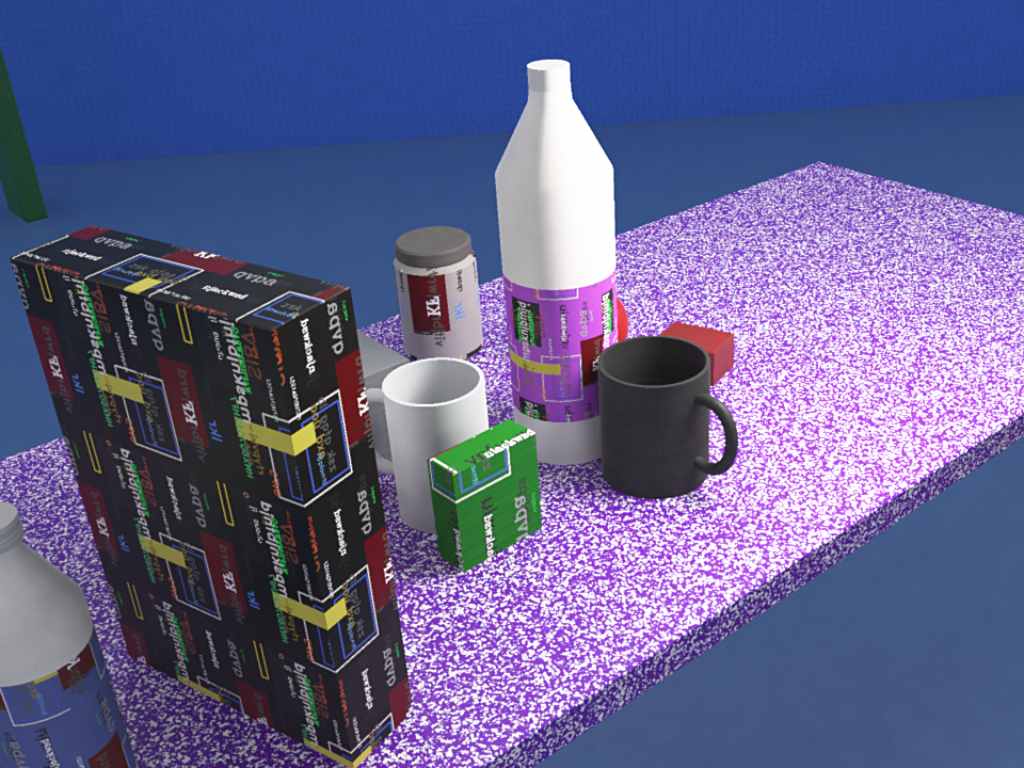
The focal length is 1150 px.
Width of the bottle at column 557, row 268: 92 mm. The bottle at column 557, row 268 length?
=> 344 mm end to end.
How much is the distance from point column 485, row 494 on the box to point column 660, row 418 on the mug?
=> Straight line: 156 mm.
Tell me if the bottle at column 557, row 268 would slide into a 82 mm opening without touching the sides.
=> No.
